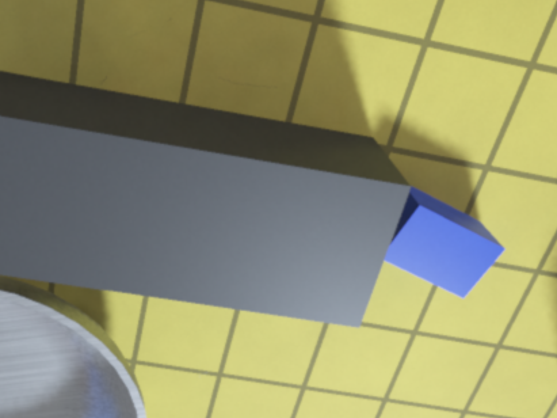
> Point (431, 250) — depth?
roughly 21.3 centimetres
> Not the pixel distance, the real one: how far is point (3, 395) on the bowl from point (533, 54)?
roughly 23.5 centimetres
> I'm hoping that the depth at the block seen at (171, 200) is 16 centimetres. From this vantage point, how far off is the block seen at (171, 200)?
roughly 17 centimetres
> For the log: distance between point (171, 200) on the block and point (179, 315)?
roughly 8.2 centimetres
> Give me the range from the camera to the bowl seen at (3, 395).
roughly 24 centimetres
